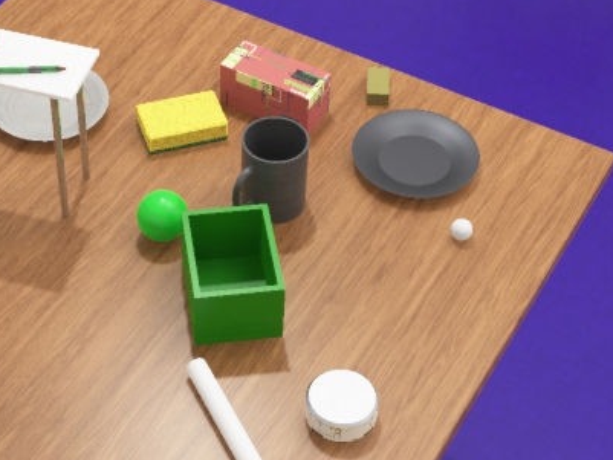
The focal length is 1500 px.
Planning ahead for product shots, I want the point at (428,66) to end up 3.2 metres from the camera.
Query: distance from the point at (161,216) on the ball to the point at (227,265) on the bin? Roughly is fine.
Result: That's roughly 0.1 metres.
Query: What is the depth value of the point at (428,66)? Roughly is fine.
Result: That's 3.3 metres.
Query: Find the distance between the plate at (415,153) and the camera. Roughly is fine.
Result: It's 2.1 metres away.
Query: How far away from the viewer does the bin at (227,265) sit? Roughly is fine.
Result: 1.9 metres.
